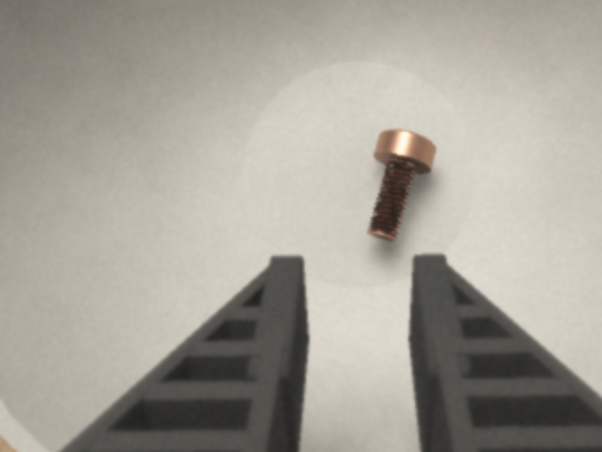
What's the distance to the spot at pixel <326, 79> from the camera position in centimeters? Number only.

15.5

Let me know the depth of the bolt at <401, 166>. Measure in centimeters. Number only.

13.8

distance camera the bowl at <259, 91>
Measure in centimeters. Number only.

15.6

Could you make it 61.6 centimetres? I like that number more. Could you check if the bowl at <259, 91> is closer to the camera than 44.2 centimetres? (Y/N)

Y.

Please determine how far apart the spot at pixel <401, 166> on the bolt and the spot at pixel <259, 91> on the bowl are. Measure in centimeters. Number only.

4.6

